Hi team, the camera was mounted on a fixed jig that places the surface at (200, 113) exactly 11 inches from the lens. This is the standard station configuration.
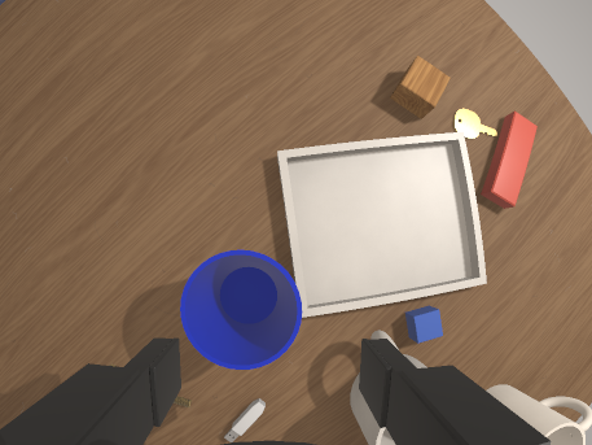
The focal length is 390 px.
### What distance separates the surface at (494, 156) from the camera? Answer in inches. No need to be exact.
It's 11 inches away.

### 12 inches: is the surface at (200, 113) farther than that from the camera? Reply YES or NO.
NO

